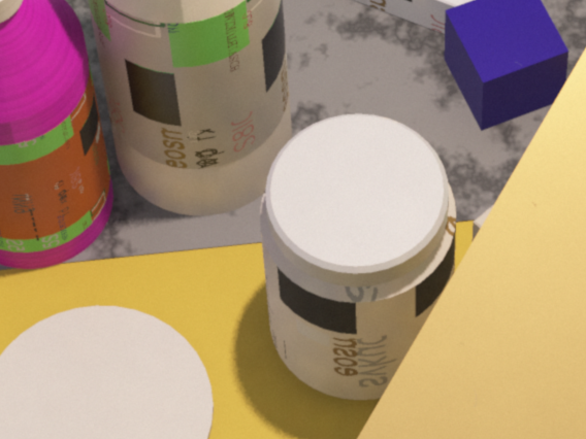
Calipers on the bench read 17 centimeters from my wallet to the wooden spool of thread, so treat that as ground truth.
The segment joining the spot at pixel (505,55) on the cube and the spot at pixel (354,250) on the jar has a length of 16 centimeters.
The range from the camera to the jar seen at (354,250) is 104 centimeters.
